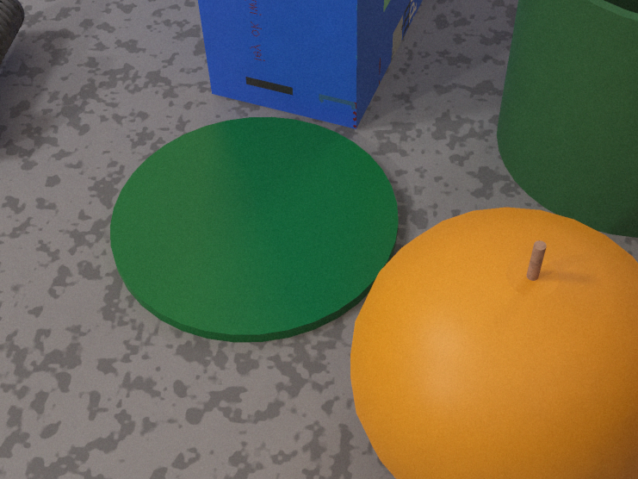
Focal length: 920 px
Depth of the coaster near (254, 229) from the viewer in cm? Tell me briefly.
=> Maybe 29.2 cm.
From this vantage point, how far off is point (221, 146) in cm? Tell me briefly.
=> The camera is 31.6 cm from point (221, 146).
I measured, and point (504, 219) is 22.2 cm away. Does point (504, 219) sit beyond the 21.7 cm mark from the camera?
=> yes
